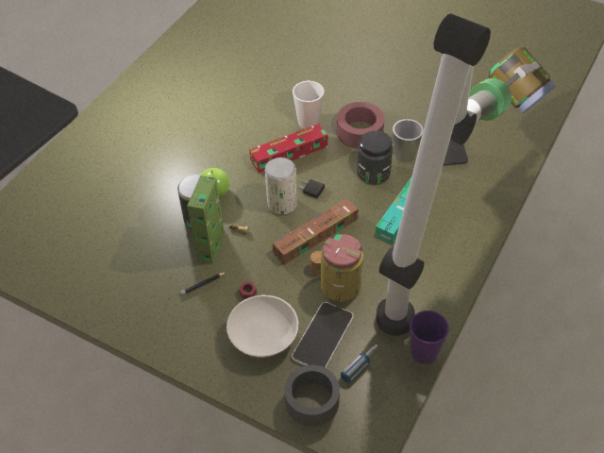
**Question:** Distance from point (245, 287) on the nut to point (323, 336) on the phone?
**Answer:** 0.7 ft

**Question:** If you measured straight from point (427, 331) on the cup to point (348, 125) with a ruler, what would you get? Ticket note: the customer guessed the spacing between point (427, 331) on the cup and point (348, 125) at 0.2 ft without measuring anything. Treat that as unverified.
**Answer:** 1.9 ft

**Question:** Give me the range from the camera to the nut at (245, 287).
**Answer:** 5.5 ft

